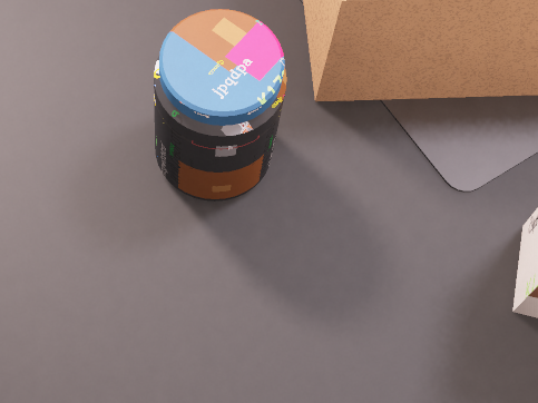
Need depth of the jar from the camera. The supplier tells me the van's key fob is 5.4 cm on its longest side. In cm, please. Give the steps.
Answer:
Real span ≈ 7.4 cm
Opposite edges: (154, 105), (282, 105)
Apparent span = 282 - 154 = 128 px
Focal length ≈ 1030 px
Distance from the camera = focal length · real span / apparent span = 1030 · 7.4 / 128 = 59.5 cm
